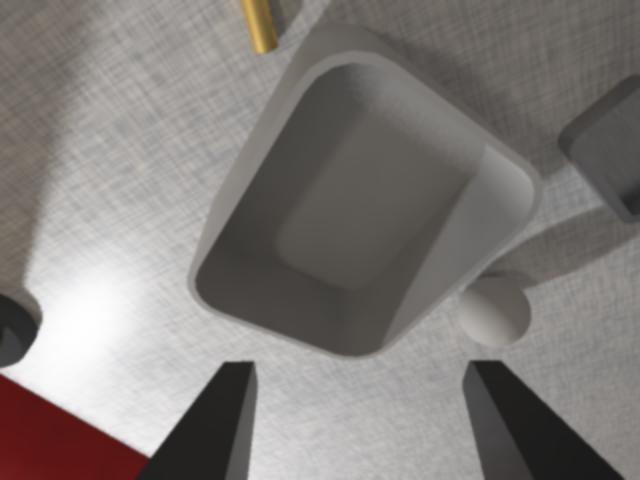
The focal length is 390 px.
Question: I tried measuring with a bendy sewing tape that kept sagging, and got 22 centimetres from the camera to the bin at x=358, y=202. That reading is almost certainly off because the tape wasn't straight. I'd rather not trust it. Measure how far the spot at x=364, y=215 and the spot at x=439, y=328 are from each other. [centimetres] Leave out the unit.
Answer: 15.8

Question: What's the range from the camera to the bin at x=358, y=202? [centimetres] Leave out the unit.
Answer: 28.5

